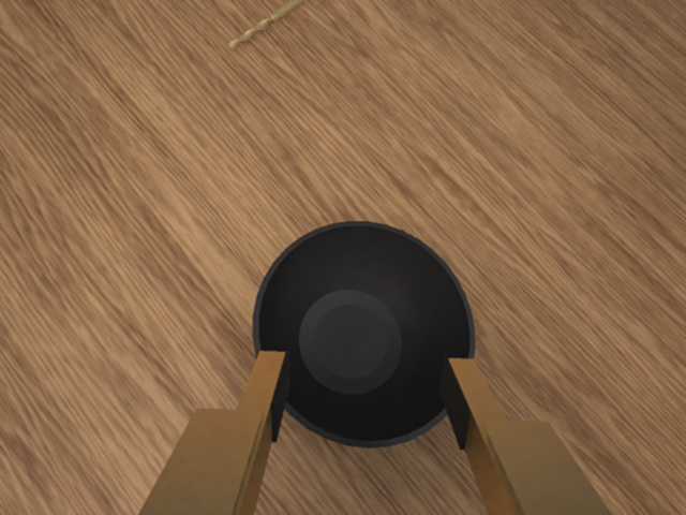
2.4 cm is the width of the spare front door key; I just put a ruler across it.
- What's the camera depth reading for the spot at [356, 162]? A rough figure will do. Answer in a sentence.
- Its depth is about 32 cm.
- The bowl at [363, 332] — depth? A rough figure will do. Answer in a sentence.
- I'd say 27 cm.
